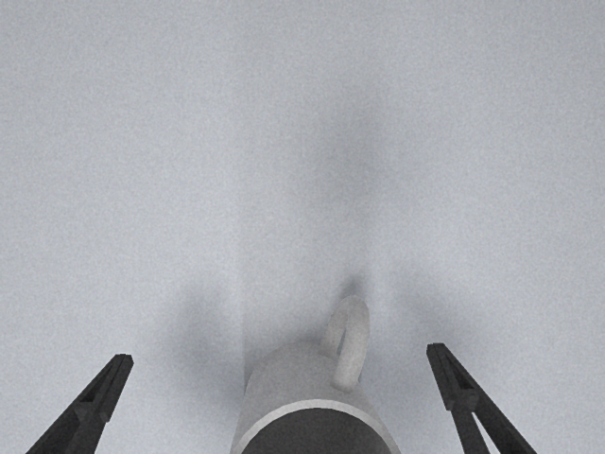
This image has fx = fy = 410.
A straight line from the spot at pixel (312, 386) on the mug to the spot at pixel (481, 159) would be 182 millimeters long.
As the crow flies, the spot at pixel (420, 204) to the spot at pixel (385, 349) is 92 millimeters.
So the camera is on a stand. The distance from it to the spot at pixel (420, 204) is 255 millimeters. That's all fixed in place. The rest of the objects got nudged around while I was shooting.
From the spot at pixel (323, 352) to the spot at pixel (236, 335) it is 57 millimeters.
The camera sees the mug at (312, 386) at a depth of 162 millimeters.
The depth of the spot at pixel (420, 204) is 255 millimeters.
